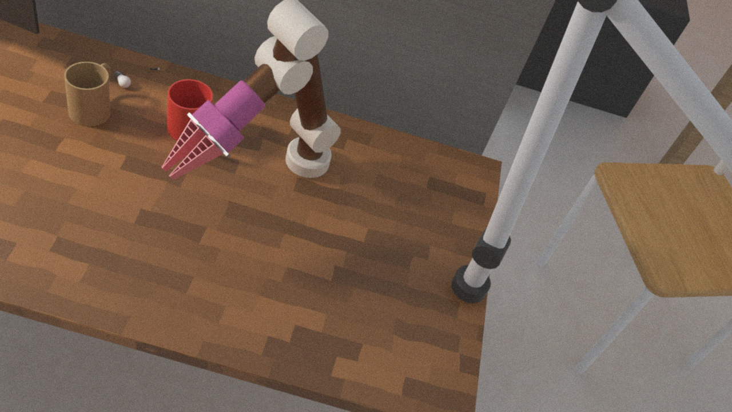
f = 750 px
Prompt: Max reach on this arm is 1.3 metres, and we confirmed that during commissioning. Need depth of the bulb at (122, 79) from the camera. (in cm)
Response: It's roughly 156.3 centimetres from the lens.

